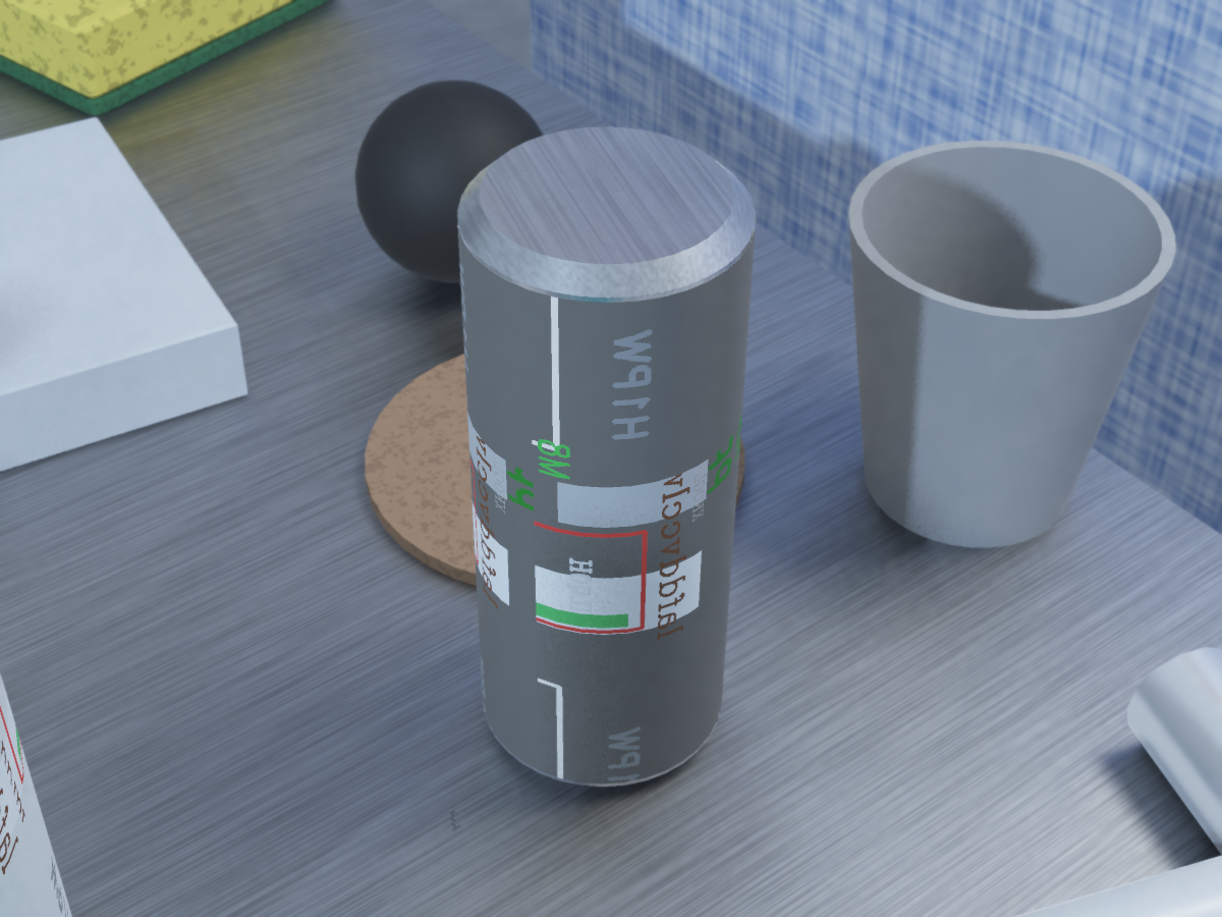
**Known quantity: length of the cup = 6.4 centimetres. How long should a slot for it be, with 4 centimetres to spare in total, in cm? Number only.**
10.4

